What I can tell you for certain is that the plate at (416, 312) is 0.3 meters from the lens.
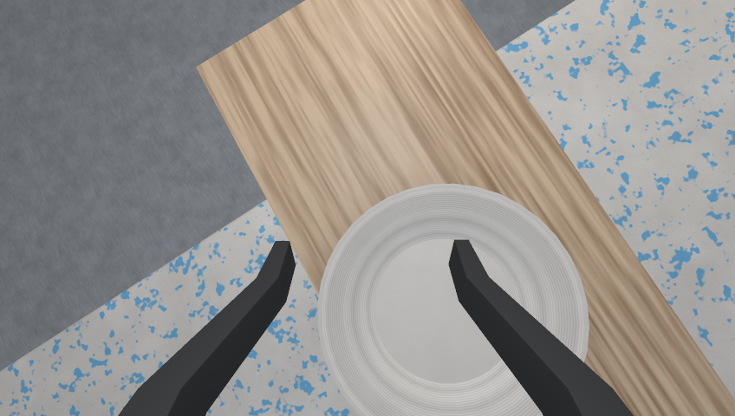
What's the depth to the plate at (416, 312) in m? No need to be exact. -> 0.3 meters
